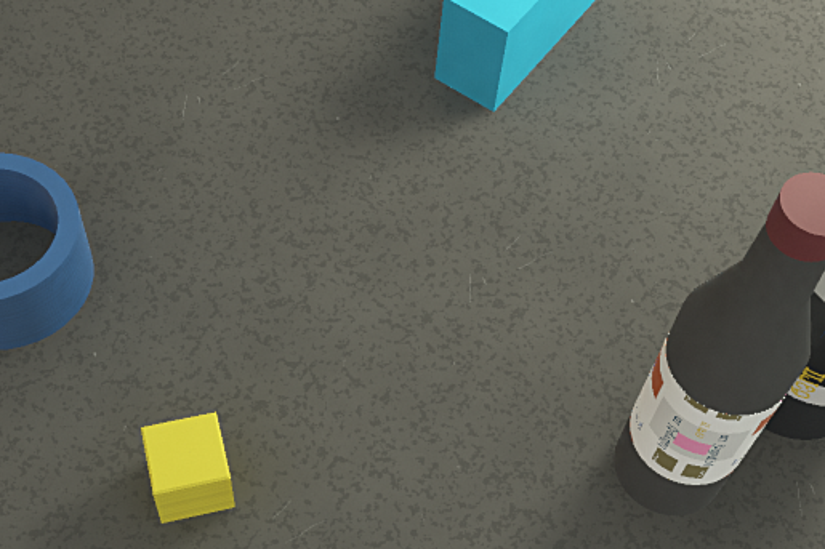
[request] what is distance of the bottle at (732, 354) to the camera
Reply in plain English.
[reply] The camera is 20.6 inches from the bottle at (732, 354).
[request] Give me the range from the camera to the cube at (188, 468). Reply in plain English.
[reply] 23.8 inches from the camera.
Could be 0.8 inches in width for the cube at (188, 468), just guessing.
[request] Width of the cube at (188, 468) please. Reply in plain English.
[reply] Somewhere near 1.4 inches.
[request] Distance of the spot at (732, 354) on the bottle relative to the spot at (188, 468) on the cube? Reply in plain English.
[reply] I get 10.4 inches.
